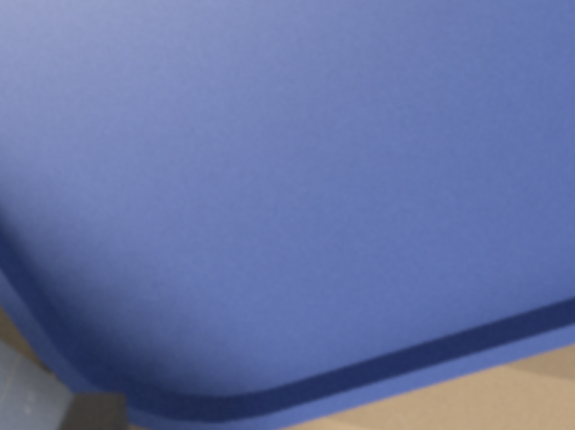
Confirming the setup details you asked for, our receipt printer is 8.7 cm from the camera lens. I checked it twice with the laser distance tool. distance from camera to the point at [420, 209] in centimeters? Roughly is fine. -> about 26 cm
